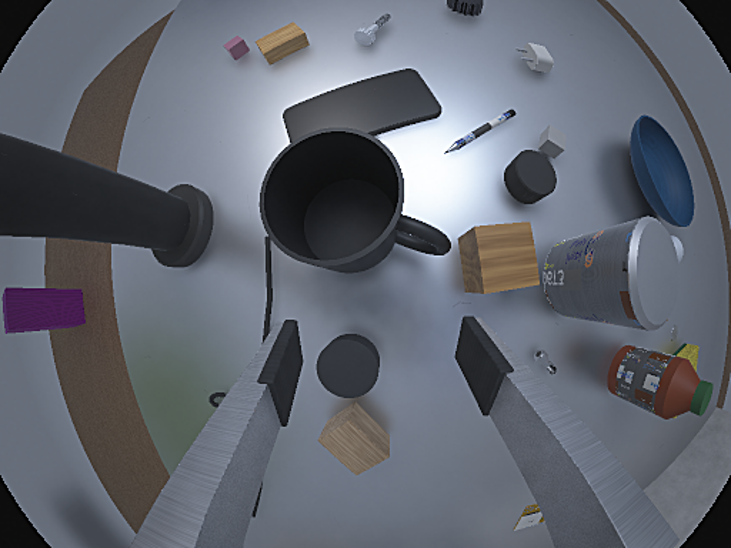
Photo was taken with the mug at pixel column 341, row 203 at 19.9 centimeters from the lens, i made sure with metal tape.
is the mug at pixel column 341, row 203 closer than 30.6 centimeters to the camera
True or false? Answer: true
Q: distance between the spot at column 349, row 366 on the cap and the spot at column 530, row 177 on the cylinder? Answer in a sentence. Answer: It comes to 19.7 centimeters.
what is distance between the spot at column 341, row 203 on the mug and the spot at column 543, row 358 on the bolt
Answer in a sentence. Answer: I get 20.9 centimeters.
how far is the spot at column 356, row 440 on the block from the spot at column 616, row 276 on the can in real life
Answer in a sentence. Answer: It comes to 19.9 centimeters.
